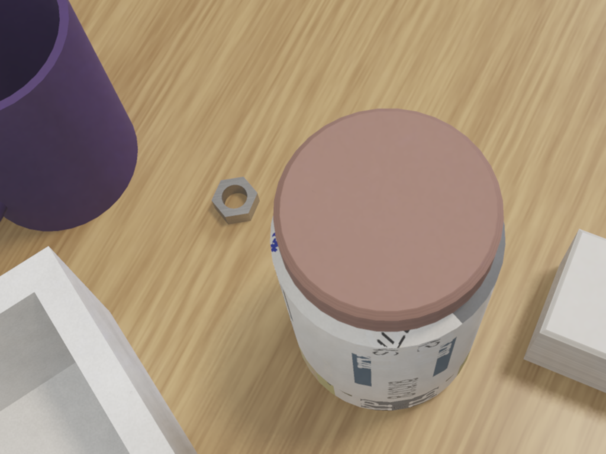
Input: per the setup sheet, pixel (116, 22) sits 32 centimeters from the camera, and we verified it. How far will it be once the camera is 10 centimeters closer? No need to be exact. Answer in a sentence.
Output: That would be 22 centimeters.
